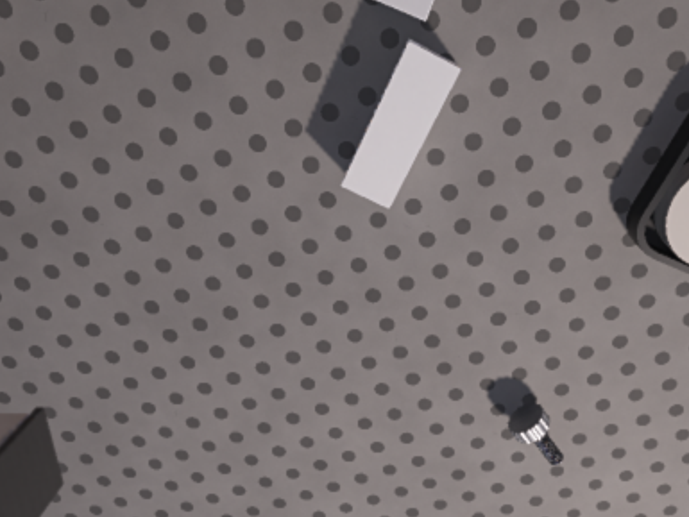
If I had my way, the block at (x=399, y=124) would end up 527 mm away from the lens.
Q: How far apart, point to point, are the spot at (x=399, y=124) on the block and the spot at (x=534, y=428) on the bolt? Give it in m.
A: 0.226 m
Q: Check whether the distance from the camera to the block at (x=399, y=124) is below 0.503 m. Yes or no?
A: yes
